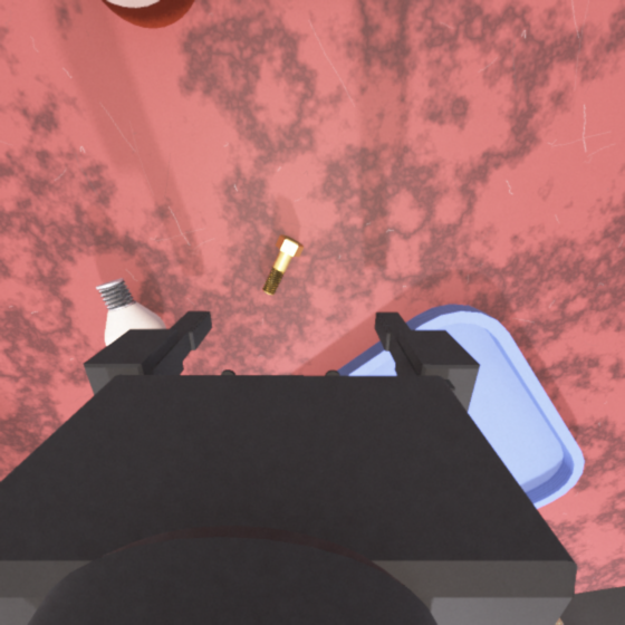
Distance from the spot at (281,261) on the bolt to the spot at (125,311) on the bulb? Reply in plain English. The spot at (125,311) on the bulb and the spot at (281,261) on the bolt are 86 millimeters apart.
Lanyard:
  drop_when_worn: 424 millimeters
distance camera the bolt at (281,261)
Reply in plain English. Seen from the camera, the bolt at (281,261) lies at a depth of 155 millimeters.
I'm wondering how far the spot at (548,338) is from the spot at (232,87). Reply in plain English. The spot at (232,87) and the spot at (548,338) are 234 millimeters apart.
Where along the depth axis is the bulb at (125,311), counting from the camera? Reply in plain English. Measured from the camera, the bulb at (125,311) is 151 millimeters away.
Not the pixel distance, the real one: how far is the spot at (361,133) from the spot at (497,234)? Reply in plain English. The vector from the spot at (361,133) to the spot at (497,234) has a length of 94 millimeters.
